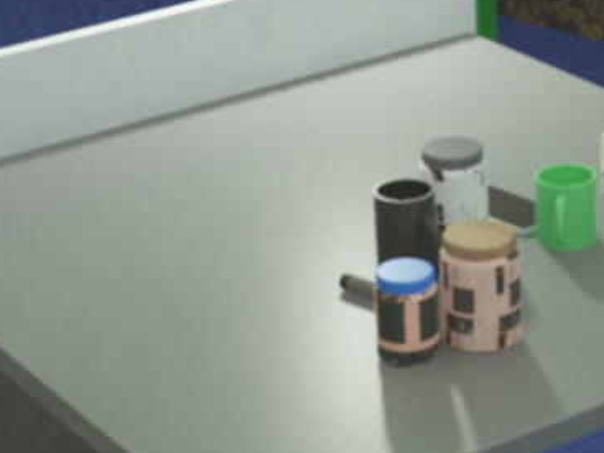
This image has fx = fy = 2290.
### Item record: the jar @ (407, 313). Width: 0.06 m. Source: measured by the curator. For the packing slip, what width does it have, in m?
0.06 m

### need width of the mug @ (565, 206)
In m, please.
0.06 m wide.

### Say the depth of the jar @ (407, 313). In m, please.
It's 2.25 m away.

